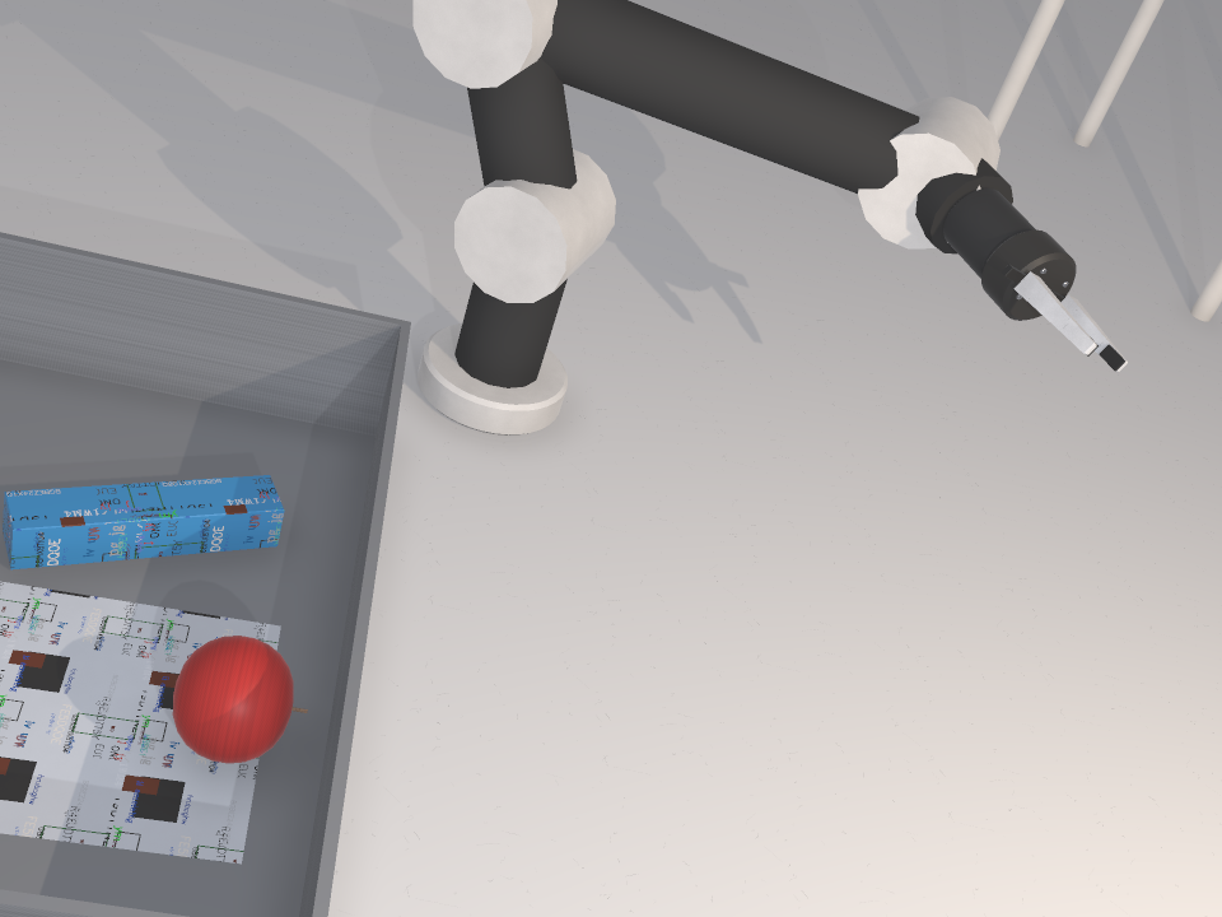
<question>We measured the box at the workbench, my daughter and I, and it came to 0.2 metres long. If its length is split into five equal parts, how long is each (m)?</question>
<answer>That comes to 0.04 metres.</answer>
